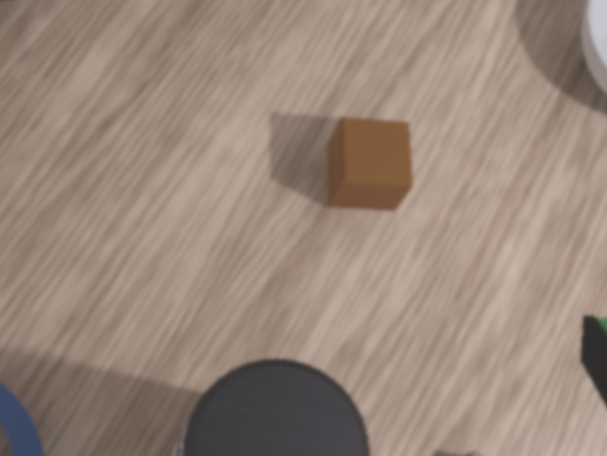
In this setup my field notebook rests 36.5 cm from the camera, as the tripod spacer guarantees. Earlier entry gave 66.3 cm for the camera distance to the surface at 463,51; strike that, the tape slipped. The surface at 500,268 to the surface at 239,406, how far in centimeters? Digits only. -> 21.8
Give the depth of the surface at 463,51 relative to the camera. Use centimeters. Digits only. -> 58
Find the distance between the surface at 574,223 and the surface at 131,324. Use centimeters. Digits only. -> 26.1
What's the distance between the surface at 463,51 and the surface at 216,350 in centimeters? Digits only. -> 24.1
